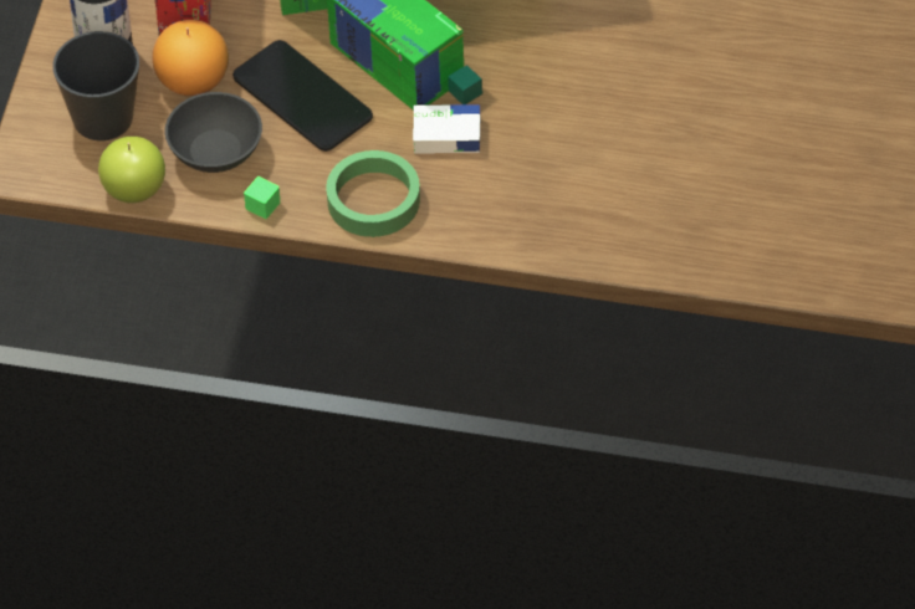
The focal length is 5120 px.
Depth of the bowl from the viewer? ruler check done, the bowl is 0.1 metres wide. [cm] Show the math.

True span = 10.0 cm (your figure)
Endpoints: (164, 132), (261, 132)
Span in pixels = 261 - 164 = 97 px
Distance = focal length * true span / span in pixels = 5120 * 10.0 / 97 = 527.8 cm
